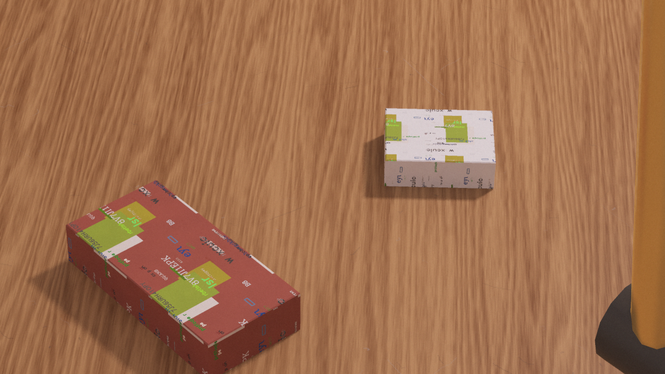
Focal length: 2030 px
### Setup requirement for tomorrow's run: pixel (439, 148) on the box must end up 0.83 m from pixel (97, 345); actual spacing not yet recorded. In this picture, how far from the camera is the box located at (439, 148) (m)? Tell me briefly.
1.66 m from the camera.

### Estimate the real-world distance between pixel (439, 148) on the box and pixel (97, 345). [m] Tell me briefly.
They're about 0.34 m apart.

